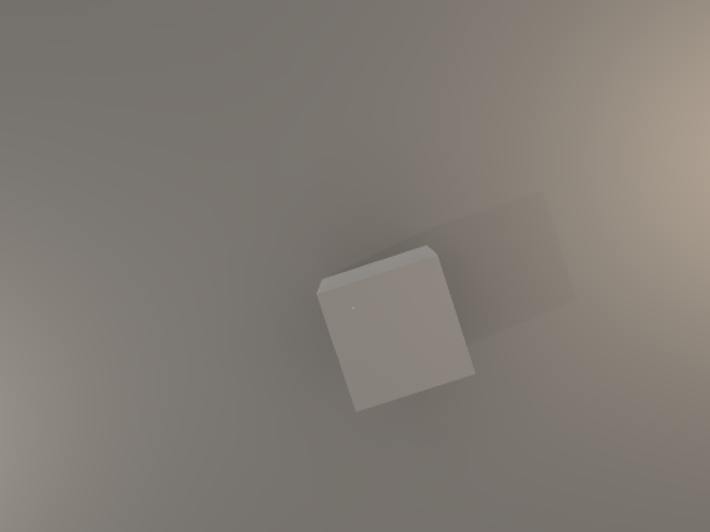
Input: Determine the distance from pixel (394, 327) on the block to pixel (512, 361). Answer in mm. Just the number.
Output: 49
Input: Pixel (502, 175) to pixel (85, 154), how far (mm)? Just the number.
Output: 117
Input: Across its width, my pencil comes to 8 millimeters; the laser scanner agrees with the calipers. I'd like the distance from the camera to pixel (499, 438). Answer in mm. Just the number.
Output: 236
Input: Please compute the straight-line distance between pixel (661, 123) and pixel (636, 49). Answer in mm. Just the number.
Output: 21
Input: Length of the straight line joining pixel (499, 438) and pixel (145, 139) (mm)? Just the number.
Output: 131
